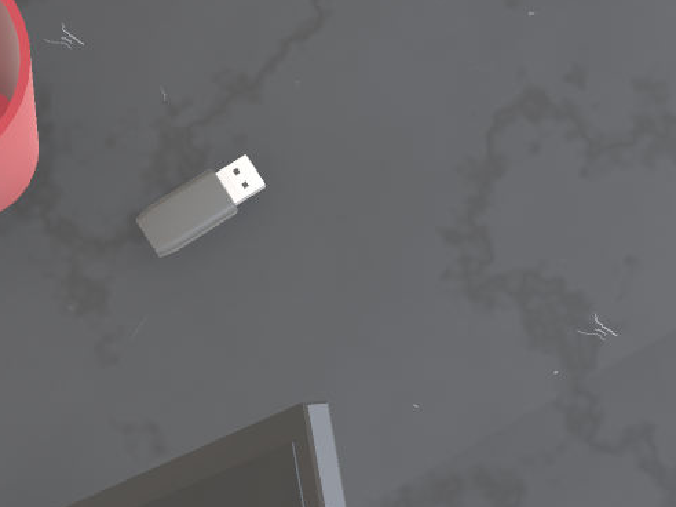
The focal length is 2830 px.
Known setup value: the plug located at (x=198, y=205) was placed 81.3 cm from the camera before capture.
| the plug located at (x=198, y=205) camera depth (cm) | 81.3 |
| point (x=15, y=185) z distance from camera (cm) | 80.3 |
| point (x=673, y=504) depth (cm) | 80.3 |
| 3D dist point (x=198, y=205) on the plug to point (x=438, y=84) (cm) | 7.9 |
